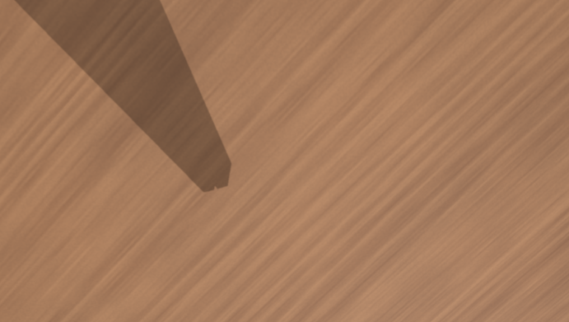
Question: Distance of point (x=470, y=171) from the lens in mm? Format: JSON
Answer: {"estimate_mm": 158}

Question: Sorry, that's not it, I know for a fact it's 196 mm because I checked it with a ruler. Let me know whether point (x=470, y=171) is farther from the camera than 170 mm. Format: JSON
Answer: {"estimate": true}

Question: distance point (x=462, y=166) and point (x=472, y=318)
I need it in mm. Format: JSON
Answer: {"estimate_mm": 75}

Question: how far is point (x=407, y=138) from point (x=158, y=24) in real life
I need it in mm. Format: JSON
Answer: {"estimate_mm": 96}

